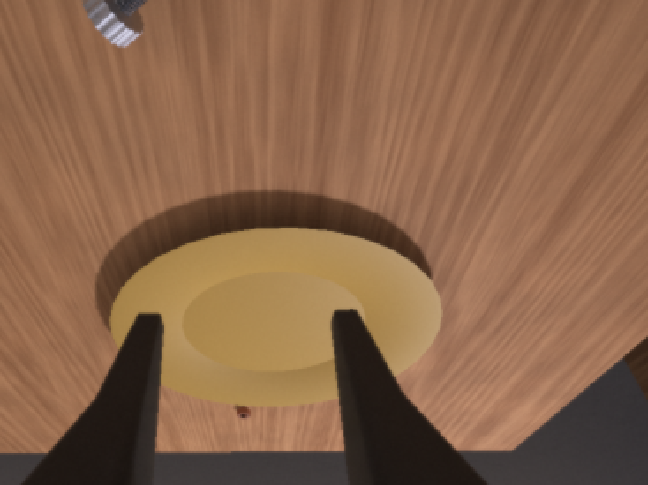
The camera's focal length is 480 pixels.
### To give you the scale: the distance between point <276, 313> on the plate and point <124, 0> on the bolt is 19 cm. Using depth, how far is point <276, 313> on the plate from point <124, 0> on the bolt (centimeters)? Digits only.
19

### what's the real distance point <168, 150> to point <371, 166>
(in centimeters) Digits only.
8.8

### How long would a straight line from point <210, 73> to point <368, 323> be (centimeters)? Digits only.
18.5

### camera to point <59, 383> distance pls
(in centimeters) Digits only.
33.4

